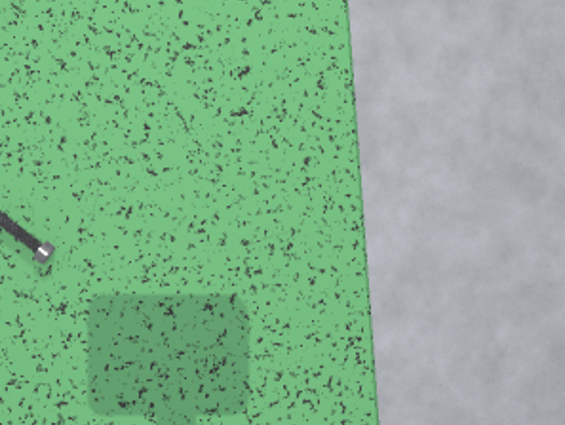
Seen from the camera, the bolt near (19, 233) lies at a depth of 31 centimetres.
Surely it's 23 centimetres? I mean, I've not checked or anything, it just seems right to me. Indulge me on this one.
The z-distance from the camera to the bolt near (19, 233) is 31 centimetres.
